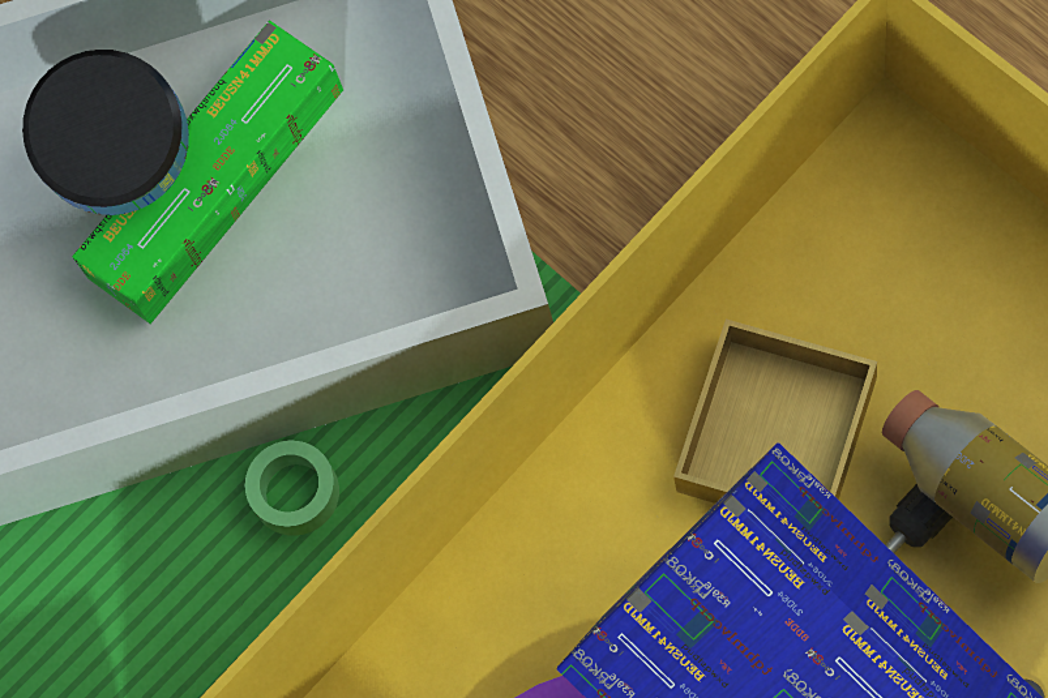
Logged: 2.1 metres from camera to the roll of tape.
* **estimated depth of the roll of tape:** 2.1 metres.
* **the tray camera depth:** 2.1 metres.
